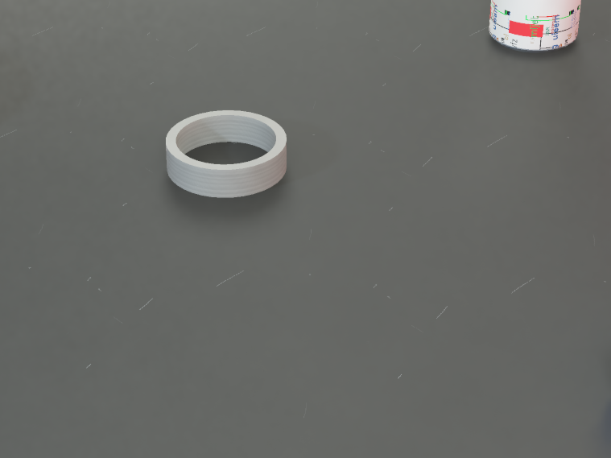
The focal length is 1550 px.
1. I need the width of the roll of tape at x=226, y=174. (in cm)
about 8.9 cm
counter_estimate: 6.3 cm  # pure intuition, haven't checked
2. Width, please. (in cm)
about 8.9 cm
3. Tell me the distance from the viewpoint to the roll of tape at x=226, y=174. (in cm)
about 113.9 cm
